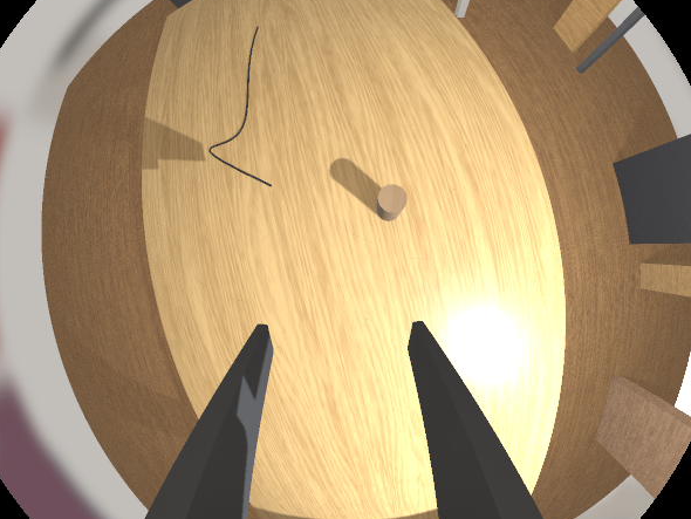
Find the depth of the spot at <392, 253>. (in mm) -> 331
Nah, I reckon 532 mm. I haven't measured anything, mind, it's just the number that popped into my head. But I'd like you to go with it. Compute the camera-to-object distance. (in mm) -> 331
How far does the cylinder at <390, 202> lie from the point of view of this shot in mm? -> 260
